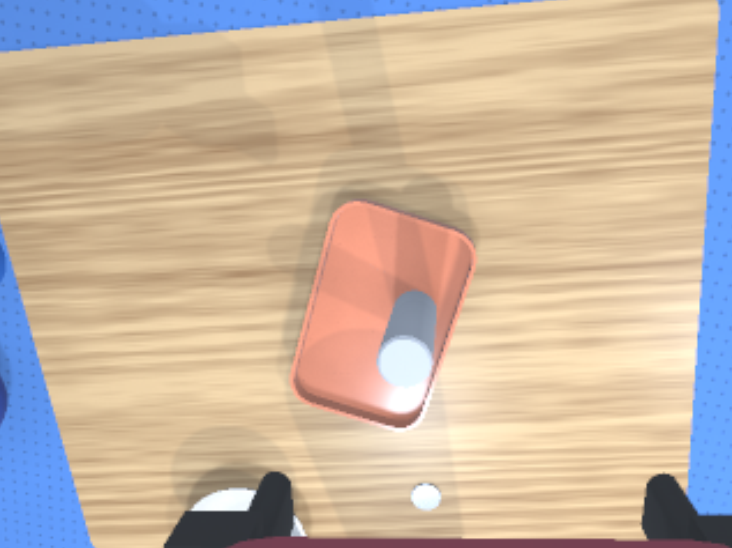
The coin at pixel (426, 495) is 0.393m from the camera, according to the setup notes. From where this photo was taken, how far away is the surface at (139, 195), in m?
0.376m

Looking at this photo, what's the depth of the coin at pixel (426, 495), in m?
0.393m

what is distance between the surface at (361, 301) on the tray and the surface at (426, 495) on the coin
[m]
0.138m

